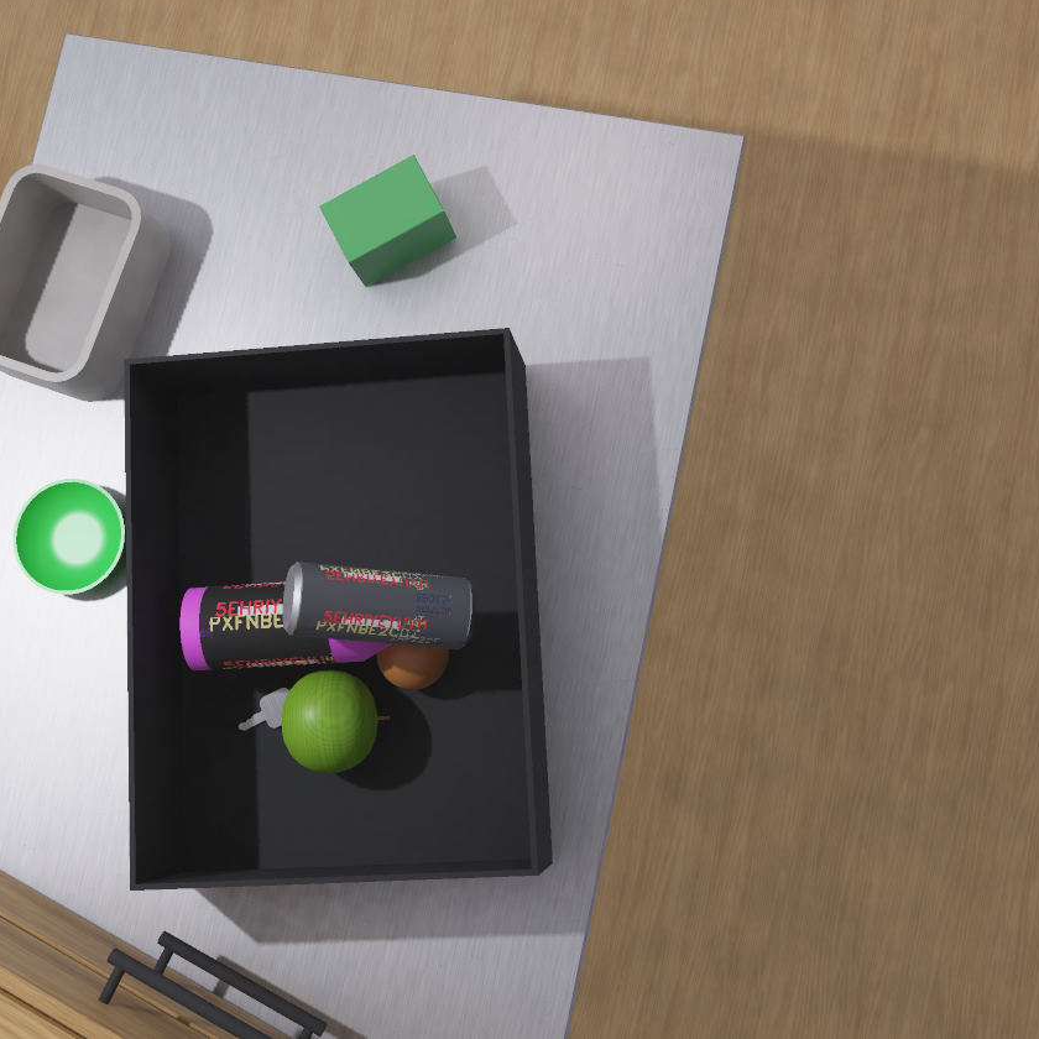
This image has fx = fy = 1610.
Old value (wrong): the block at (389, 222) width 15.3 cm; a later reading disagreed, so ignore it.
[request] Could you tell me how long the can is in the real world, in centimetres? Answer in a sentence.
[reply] That's around 13.8 cm.
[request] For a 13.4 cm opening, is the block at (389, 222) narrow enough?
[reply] yes
